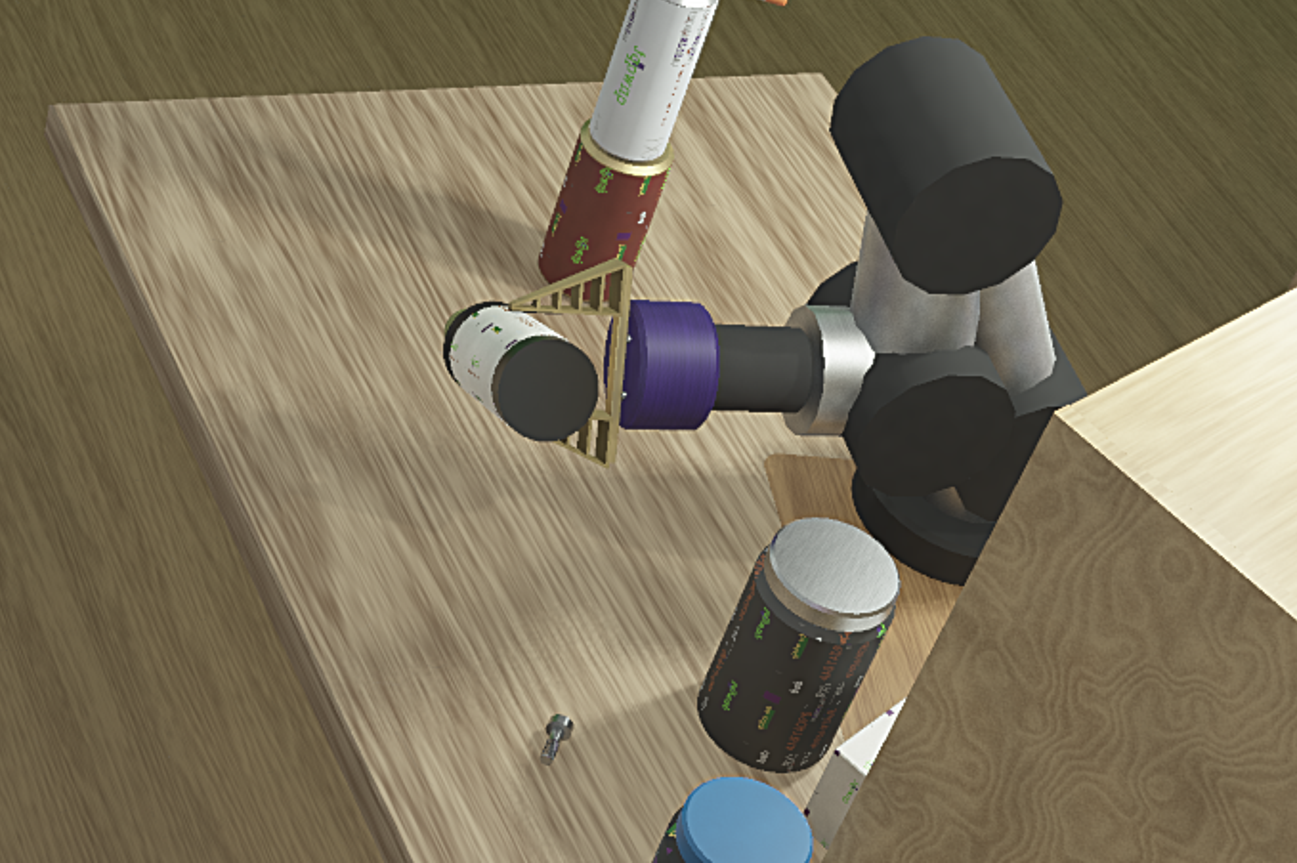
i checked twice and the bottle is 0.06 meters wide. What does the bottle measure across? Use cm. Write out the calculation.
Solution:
Actual size = 6.0 cm (as stated)
There's nothing to calculate: the width is 6.0 cm.
